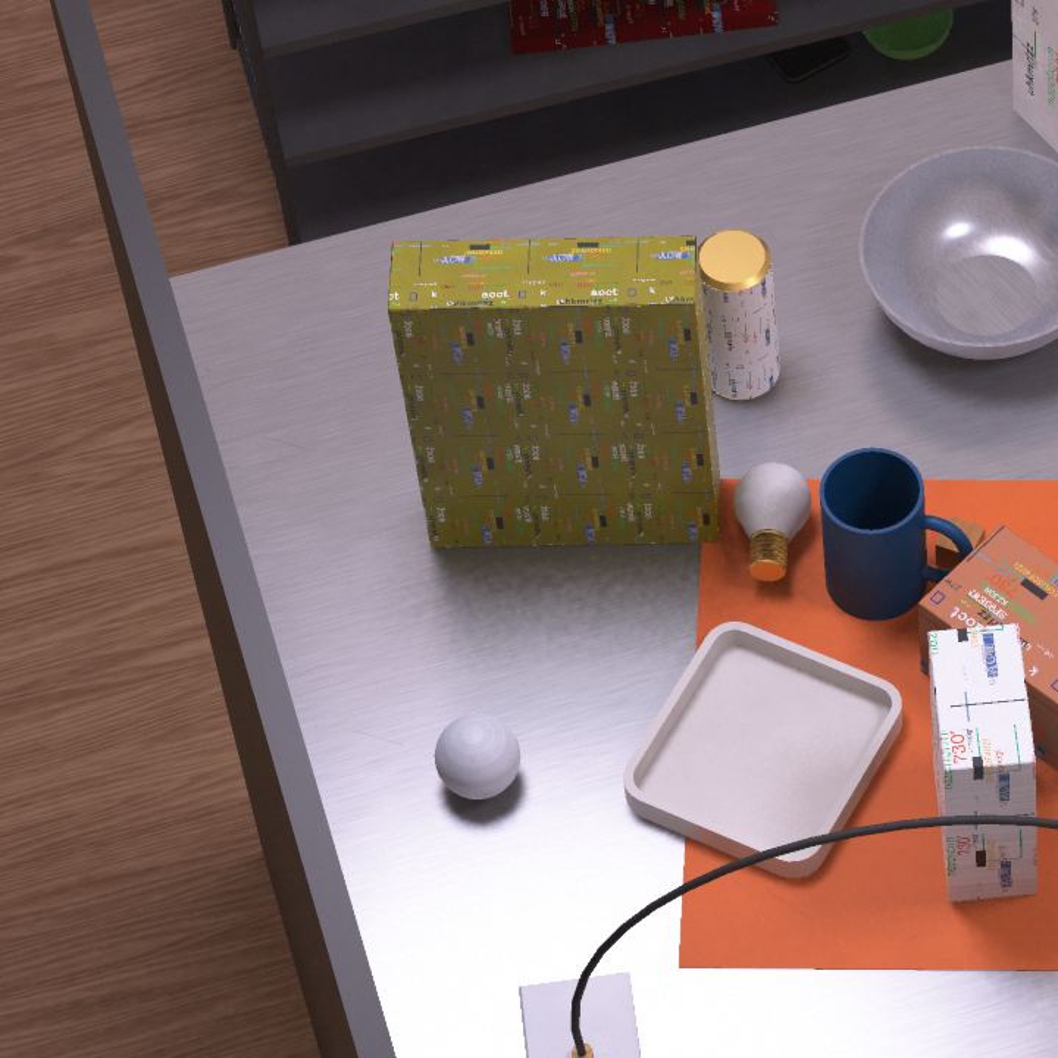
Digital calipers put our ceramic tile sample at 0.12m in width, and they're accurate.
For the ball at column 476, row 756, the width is 0.05m.
